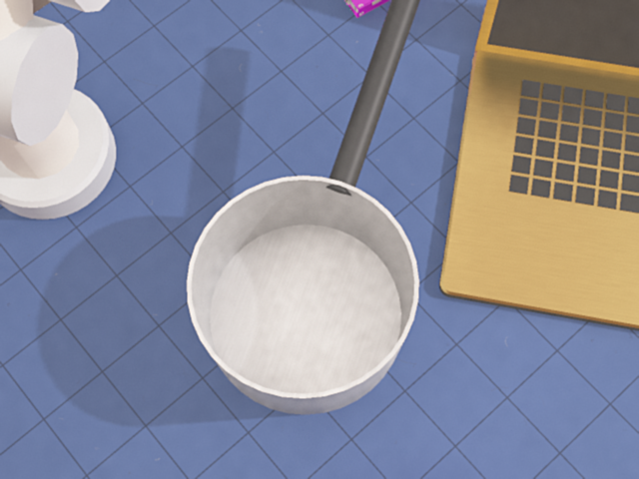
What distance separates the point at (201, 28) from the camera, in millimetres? around 829mm
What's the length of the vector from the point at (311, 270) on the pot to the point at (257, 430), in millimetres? around 139mm
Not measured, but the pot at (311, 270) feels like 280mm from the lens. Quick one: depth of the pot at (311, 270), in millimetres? around 743mm
